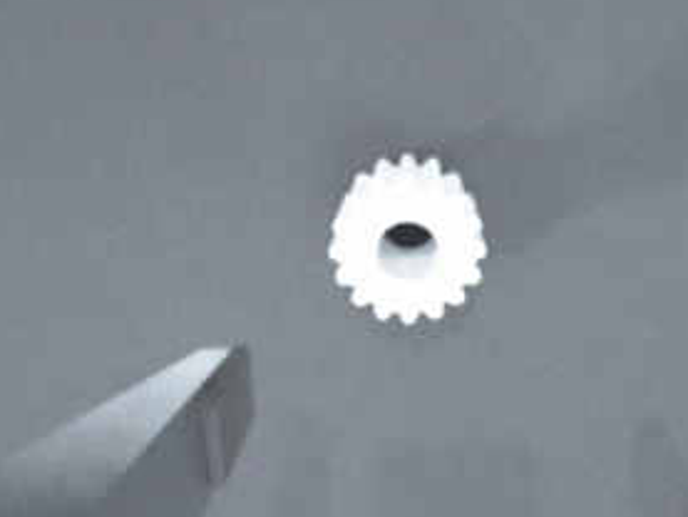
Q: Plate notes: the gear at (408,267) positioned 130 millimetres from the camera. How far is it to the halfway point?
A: 65 millimetres
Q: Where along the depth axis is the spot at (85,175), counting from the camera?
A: 143 millimetres
